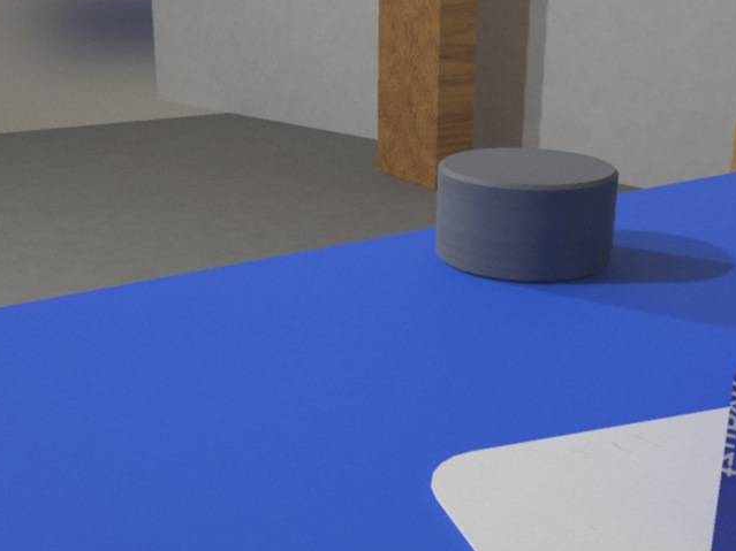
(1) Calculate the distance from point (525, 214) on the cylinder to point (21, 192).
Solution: Just about 3274 mm.
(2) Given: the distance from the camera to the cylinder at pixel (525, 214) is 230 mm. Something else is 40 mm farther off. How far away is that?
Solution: That would be 270 mm.
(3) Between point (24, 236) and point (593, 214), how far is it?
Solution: It comes to 2788 mm.
